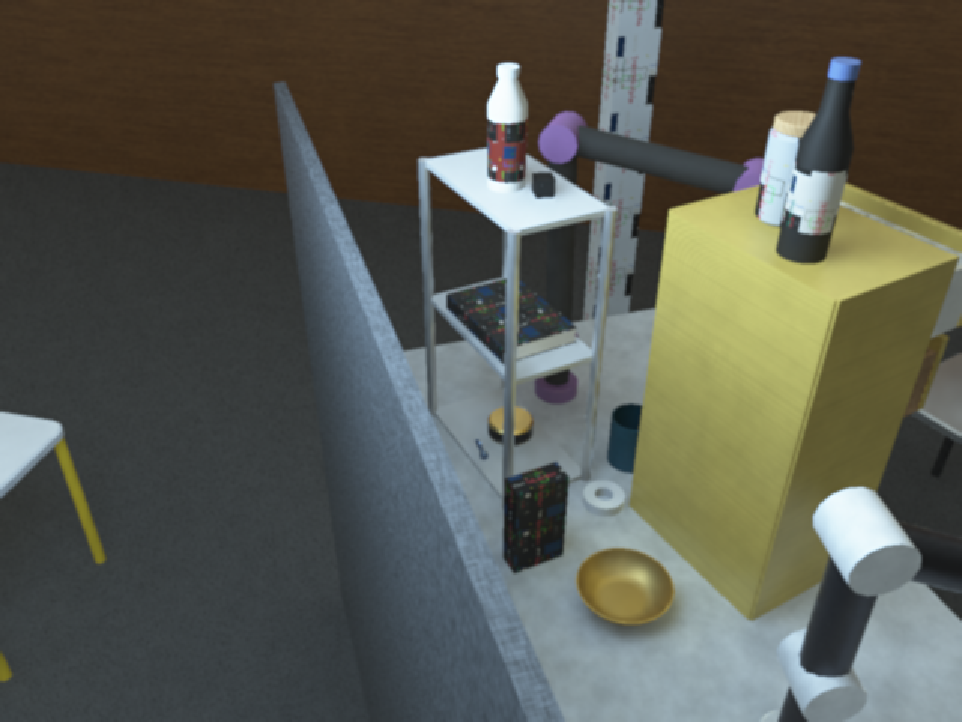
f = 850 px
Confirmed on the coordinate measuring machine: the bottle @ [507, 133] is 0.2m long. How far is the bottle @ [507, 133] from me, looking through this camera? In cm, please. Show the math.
True span = 20.0 cm (as stated)
Opposite edges: (507, 63), (507, 191)
Apparent span = 191 - 63 = 128 px
Distance = focal length · true span / apparent span = 850 · 20.0 / 128 = 132.8 cm
